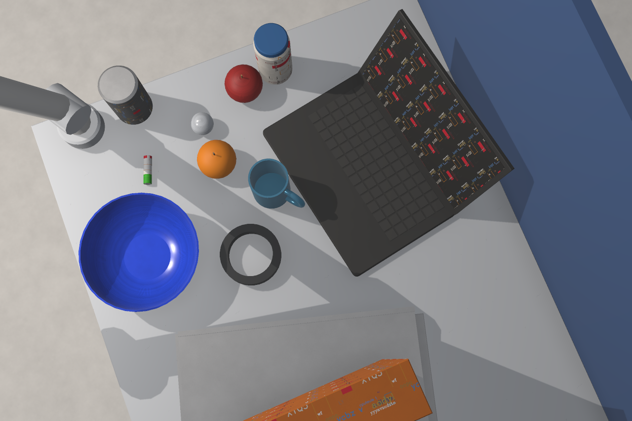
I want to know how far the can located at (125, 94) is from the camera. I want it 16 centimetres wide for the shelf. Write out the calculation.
Real size ≈ 6.3 cm
Edges: (110, 107), (140, 82)
Size in pixels = sqrt((140 - 110)^2 + (107 - 82)^2) = 39 px
Focal length ≈ 770 px
Distance = focal length * real size / size in pixels = 770 * 6.3 / 39 = 124.4 cm
